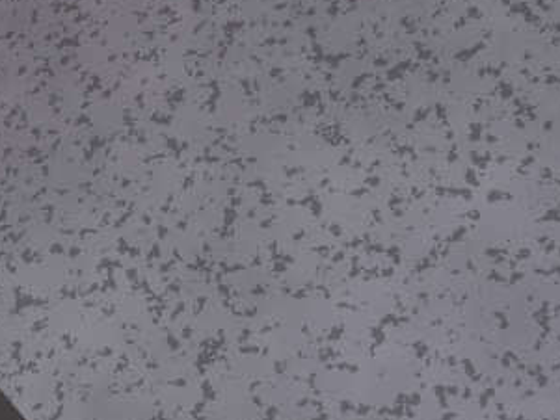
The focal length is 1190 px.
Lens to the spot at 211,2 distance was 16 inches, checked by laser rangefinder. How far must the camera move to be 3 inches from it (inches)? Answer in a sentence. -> That would be 13 inches.
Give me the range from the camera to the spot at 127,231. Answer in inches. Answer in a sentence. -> The camera is separated from the spot at 127,231 by 14.8 inches.
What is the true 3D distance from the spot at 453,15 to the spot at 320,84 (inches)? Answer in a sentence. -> Measured in 3D, the distance from the spot at 453,15 to the spot at 320,84 is 1.8 inches.
